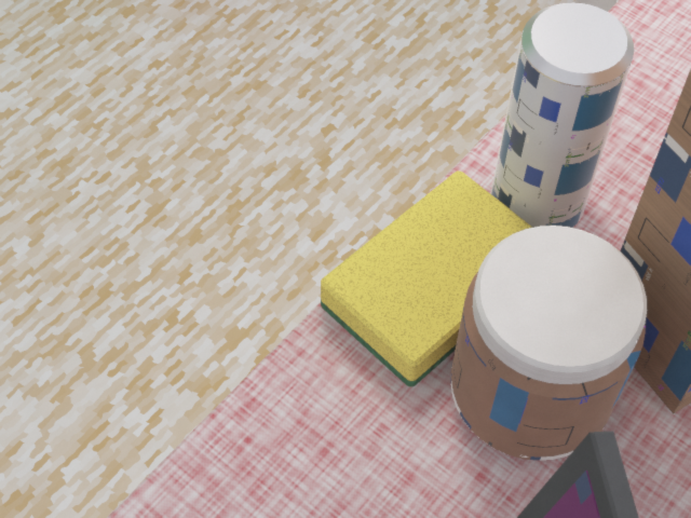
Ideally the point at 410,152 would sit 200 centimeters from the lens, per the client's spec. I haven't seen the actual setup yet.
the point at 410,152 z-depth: 180.8 centimeters
